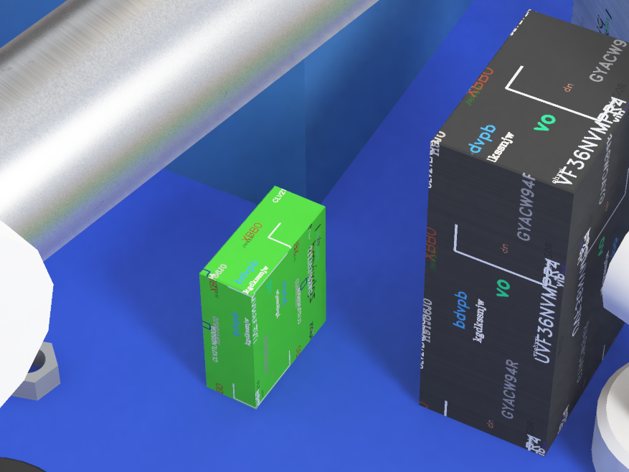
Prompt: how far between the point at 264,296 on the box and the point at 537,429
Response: 14 cm.

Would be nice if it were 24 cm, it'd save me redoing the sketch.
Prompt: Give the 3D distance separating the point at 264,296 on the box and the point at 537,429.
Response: 14 cm.

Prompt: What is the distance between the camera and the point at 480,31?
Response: 121.1 cm.

